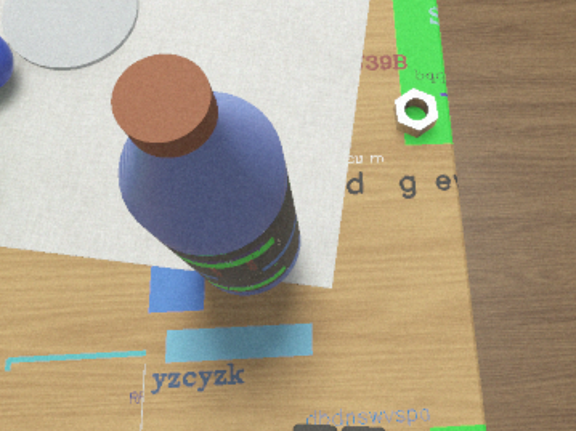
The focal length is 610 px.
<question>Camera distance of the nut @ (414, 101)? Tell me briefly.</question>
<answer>391mm from the camera.</answer>
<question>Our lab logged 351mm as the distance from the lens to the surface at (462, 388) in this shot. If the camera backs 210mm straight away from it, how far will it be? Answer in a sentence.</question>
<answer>It works out to 561mm.</answer>
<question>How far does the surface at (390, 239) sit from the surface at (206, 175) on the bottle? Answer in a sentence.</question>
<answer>I get 190mm.</answer>
